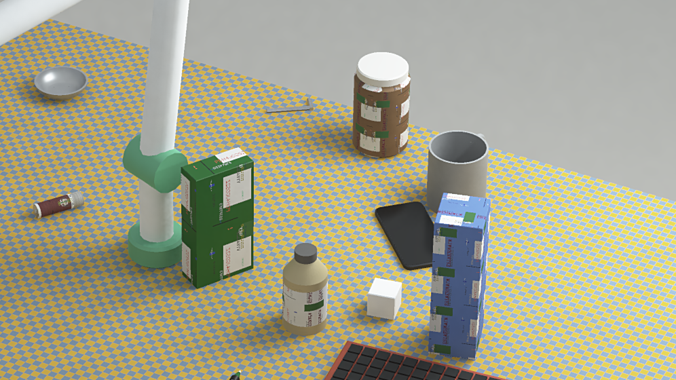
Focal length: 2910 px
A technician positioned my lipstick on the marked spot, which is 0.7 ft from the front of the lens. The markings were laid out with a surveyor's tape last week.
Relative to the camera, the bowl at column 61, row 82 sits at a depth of 14.3 ft.
